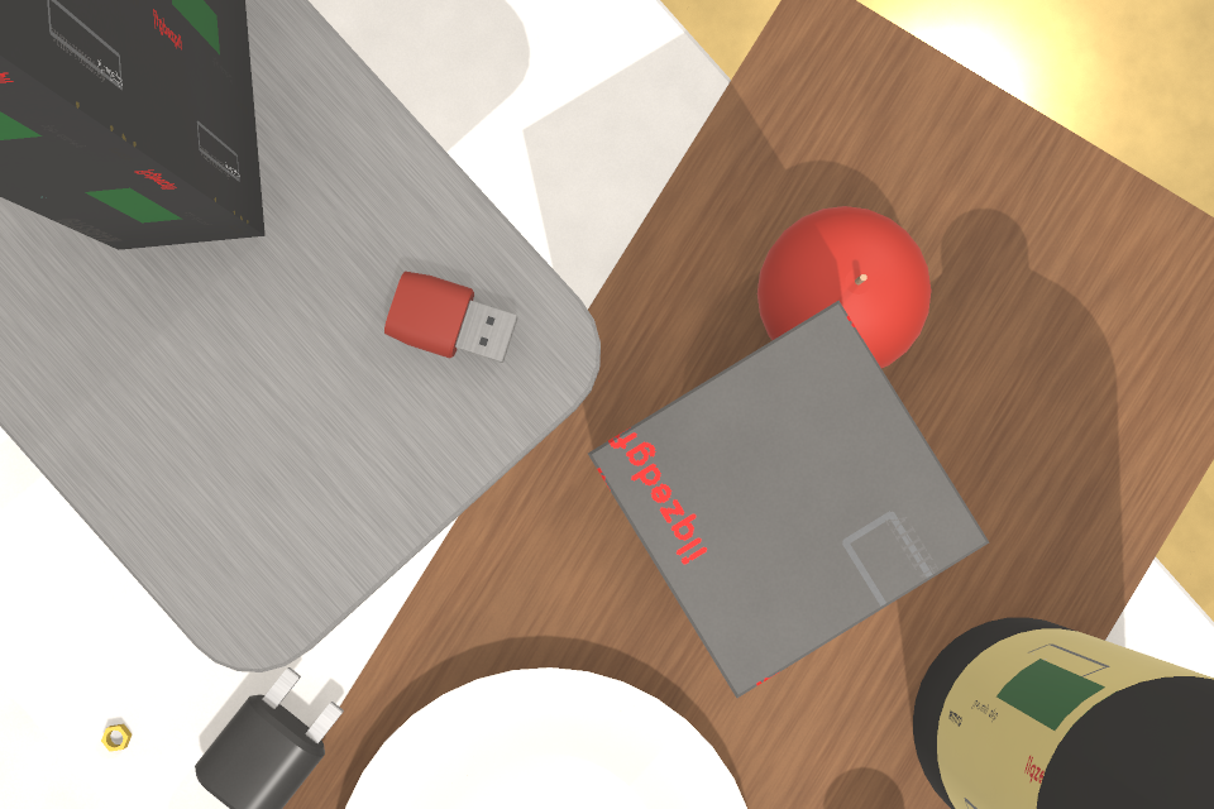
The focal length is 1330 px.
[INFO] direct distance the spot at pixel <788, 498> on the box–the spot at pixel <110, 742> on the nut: 13.4 inches.
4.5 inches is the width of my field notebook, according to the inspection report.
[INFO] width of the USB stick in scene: 0.7 inches.
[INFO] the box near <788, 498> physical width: 2.9 inches.
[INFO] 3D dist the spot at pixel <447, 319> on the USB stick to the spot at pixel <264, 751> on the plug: 10.6 inches.
